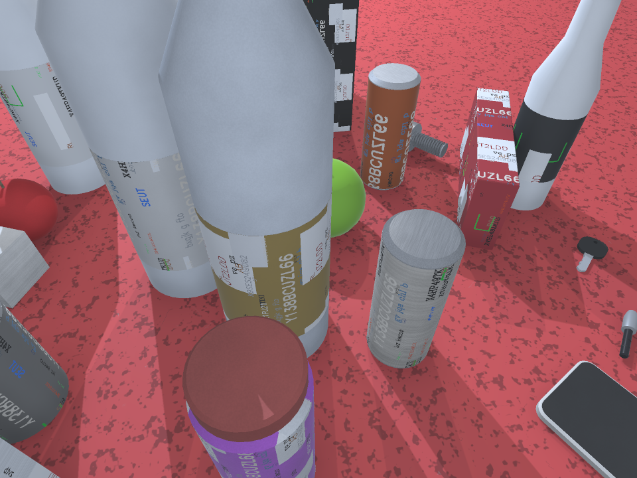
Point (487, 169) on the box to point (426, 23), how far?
630 millimeters

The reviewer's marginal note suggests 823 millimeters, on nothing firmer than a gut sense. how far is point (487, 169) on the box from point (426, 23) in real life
630 millimeters

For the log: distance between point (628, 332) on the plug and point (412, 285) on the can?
232 millimeters

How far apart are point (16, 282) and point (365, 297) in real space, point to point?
323 millimeters

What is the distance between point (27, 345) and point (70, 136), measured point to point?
262 millimeters

